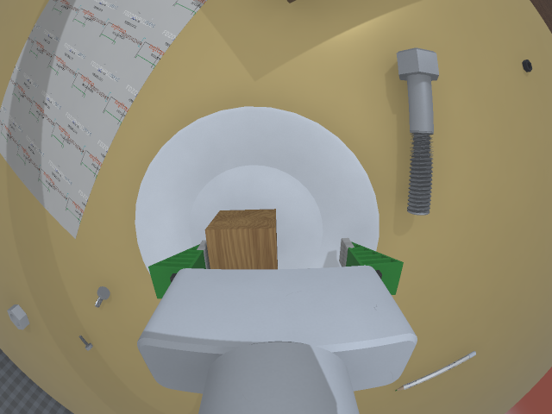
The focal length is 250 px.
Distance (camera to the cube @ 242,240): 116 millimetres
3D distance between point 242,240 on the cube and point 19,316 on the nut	332 millimetres
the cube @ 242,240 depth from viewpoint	116 millimetres
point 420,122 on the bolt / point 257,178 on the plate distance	98 millimetres
